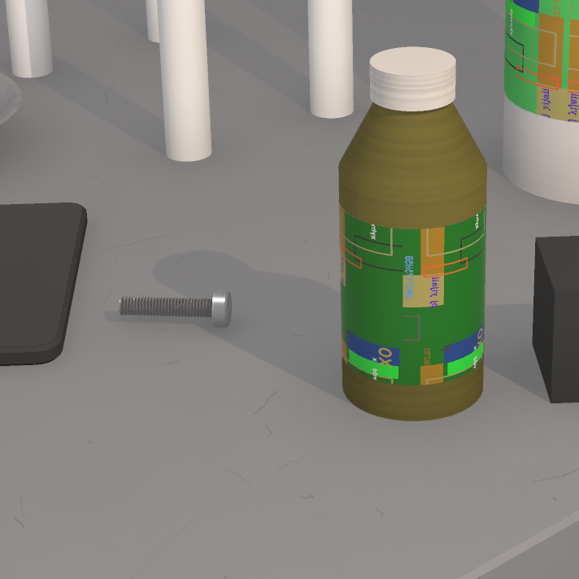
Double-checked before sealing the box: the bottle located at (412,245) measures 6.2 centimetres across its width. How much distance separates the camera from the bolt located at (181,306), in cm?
87.5 centimetres

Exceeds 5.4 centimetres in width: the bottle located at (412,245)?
Yes

